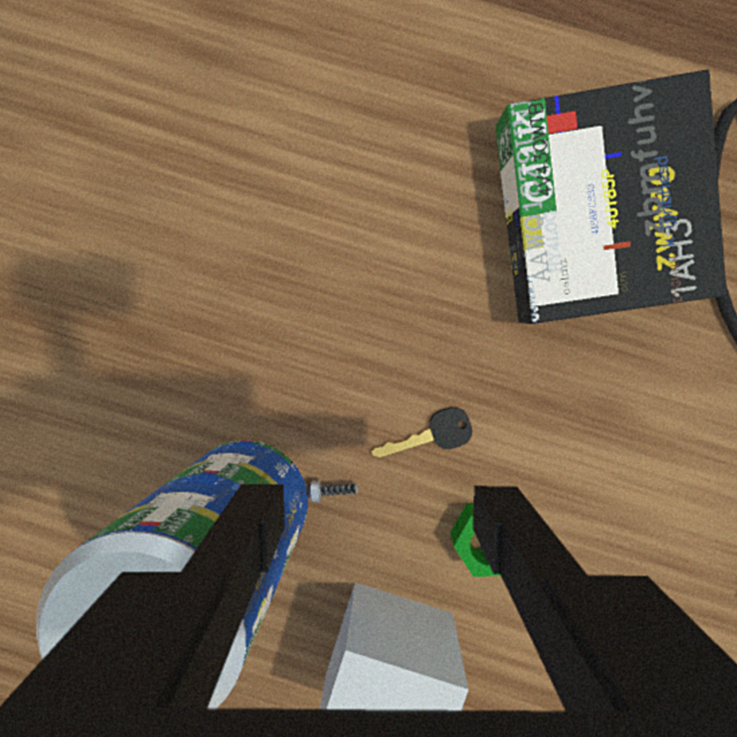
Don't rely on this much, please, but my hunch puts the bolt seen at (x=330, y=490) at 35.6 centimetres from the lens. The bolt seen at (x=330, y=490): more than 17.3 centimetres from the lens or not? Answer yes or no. yes
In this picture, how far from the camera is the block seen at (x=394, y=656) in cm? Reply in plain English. The camera sees the block seen at (x=394, y=656) at a depth of 22.1 centimetres.
